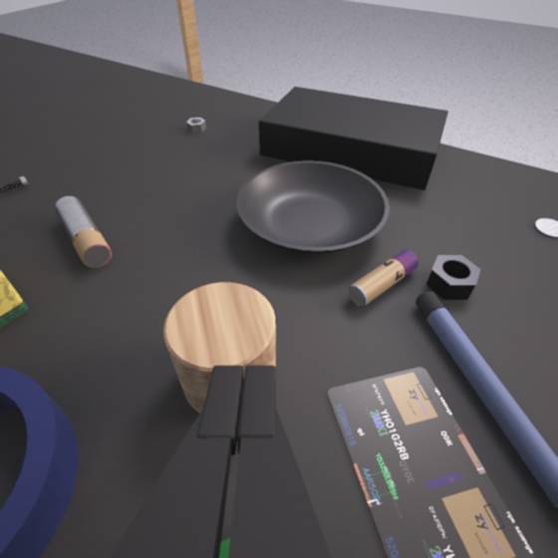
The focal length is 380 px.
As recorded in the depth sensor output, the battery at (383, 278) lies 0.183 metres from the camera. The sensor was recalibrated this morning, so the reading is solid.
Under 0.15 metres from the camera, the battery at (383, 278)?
No
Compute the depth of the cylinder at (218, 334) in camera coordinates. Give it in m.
Depth: 0.128 metres.
